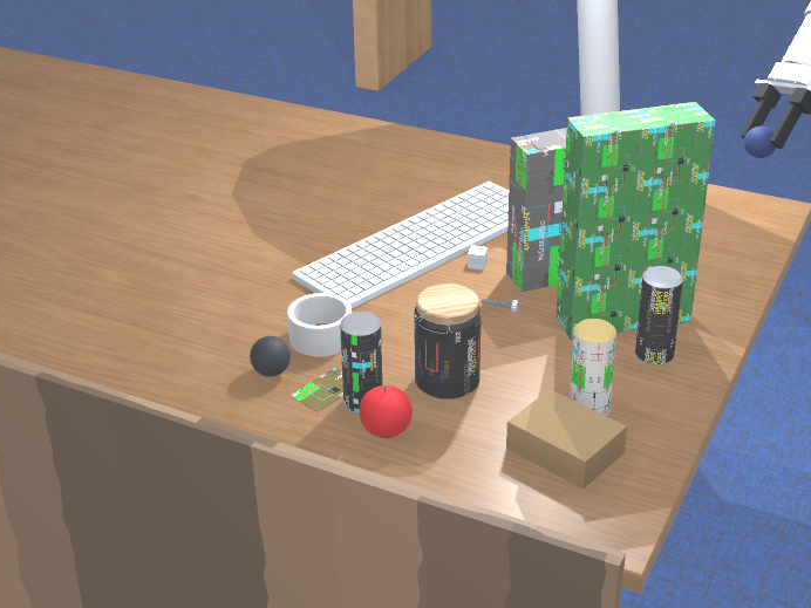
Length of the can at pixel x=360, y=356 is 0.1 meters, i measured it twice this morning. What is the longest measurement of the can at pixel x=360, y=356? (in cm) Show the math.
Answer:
Actual size = 10.0 cm, as given
There's nothing to calculate: the length is 10.0 cm.
